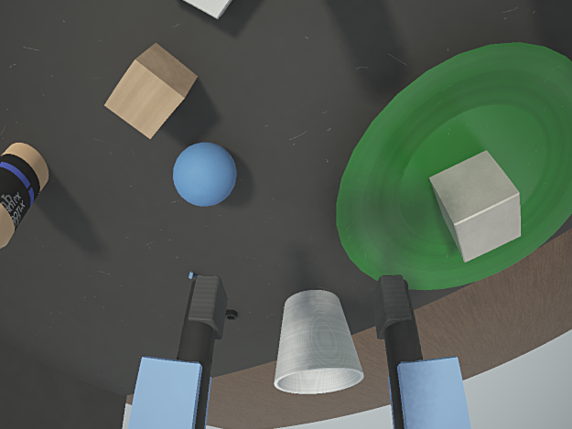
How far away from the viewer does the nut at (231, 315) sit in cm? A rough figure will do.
34 centimeters.
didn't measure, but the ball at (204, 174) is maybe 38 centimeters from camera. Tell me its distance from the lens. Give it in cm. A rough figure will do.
18 centimeters.
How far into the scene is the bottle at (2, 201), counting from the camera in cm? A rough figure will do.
16 centimeters.
